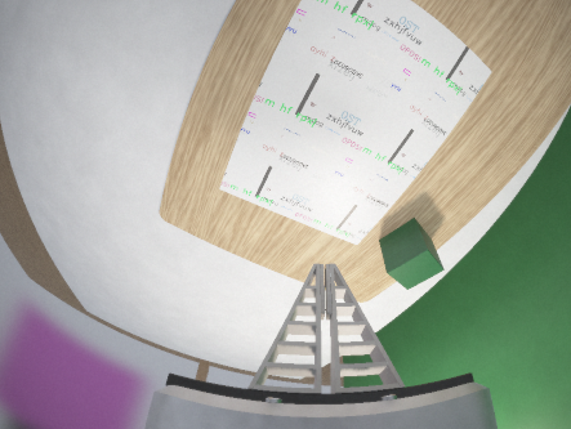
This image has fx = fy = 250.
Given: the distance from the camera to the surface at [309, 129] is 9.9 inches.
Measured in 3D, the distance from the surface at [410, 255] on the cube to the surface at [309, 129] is 7.6 inches.
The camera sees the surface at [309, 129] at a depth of 9.9 inches.
